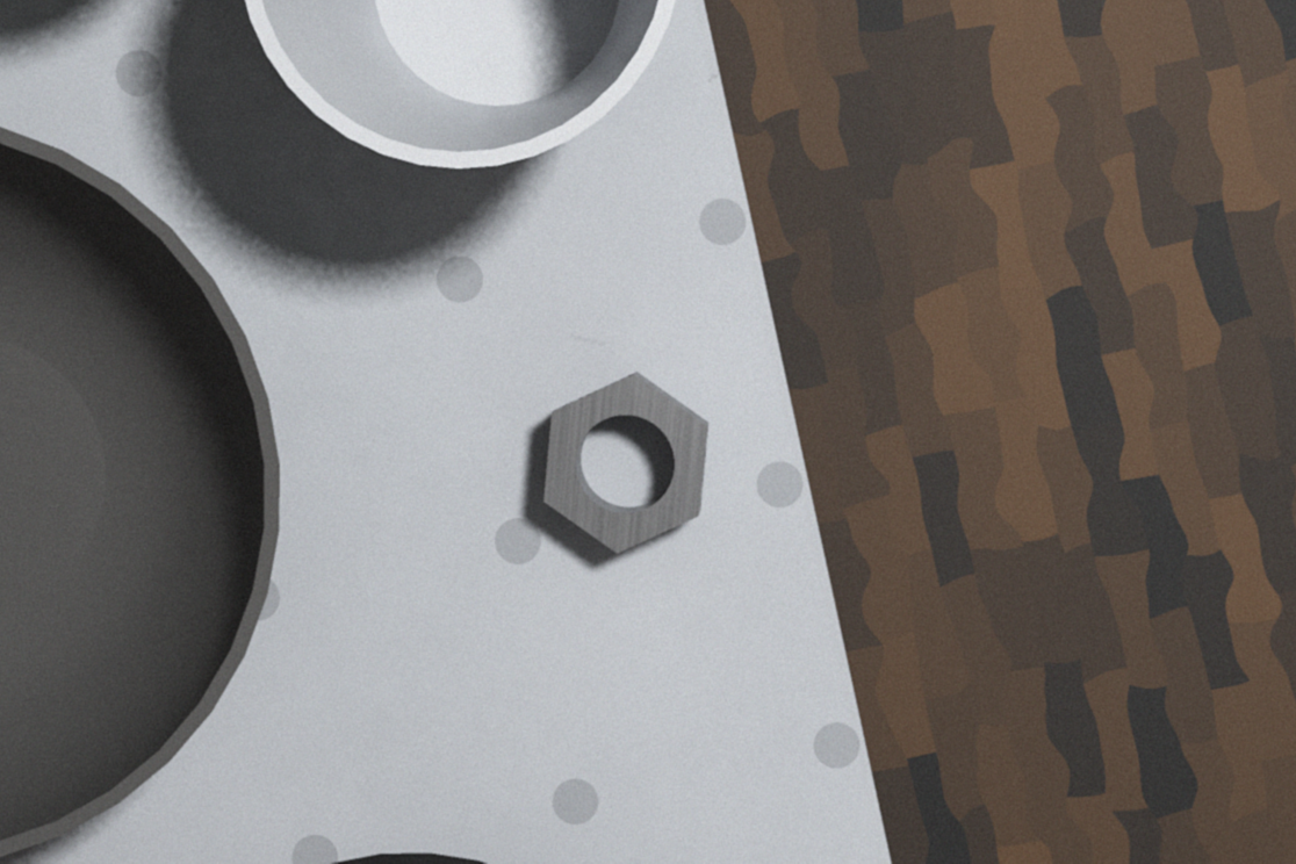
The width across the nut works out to 37 mm.
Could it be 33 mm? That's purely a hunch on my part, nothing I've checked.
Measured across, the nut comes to 37 mm.
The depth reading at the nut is 670 mm.
